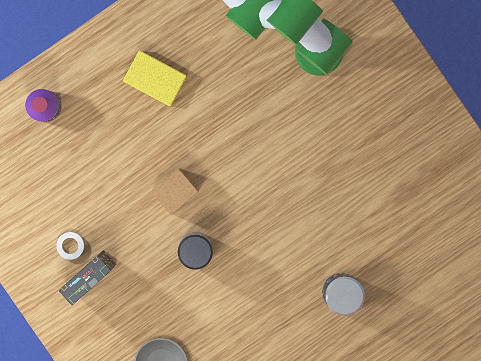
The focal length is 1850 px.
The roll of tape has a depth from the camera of 3.58 m.
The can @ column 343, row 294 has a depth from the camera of 3.49 m.
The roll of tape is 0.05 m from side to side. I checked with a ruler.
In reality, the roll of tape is 0.05 m wide.
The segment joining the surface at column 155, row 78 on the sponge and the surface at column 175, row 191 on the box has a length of 0.21 m.
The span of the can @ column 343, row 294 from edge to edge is 0.08 m.
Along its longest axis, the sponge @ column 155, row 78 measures 0.1 m.
